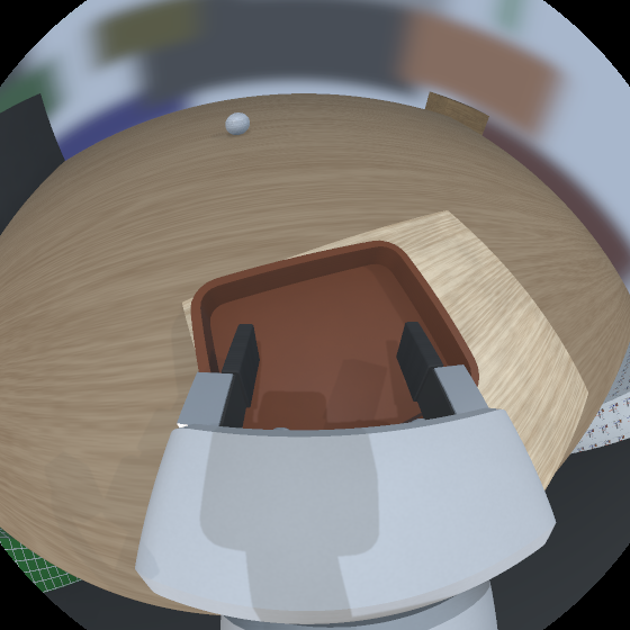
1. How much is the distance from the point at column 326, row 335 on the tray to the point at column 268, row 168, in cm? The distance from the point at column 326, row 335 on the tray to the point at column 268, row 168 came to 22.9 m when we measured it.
I think there's been a mix-up: it looks like 22.9 centimeters, not 22.9 m.
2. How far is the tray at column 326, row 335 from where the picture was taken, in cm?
Around 13.8 centimeters
